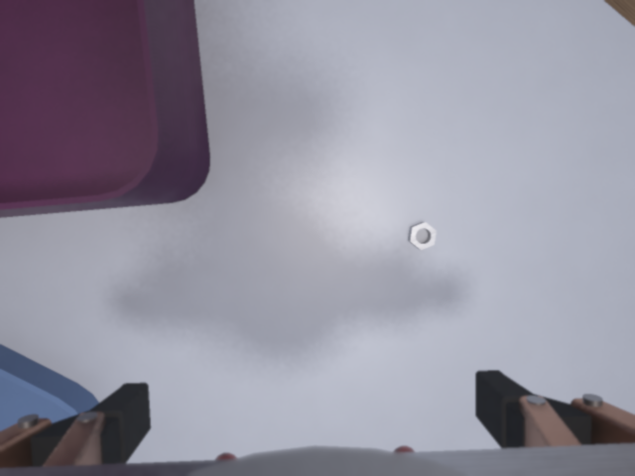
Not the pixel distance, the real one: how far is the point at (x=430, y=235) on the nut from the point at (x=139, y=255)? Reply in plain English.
The vector from the point at (x=430, y=235) on the nut to the point at (x=139, y=255) has a length of 15.5cm.

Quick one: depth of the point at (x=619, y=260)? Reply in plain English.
The distance from the camera to the point at (x=619, y=260) is 23.5cm.

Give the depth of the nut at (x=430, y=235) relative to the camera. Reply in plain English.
The depth of the nut at (x=430, y=235) is 22.6cm.

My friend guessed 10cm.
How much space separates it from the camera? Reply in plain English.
The distance from the camera to the nut at (x=430, y=235) is 22.6cm.

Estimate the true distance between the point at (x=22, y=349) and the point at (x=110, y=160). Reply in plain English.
From the point at (x=22, y=349) to the point at (x=110, y=160) it is 11.3cm.

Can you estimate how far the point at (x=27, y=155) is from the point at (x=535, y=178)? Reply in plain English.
As the crow flies, the point at (x=535, y=178) to the point at (x=27, y=155) is 26.7cm.

